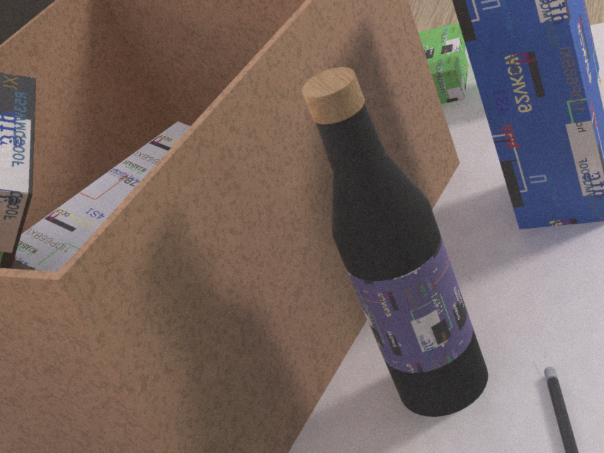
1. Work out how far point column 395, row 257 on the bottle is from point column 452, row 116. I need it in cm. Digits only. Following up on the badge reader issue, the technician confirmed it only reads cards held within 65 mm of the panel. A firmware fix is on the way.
39.1
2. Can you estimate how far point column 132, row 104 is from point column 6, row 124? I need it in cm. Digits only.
32.9
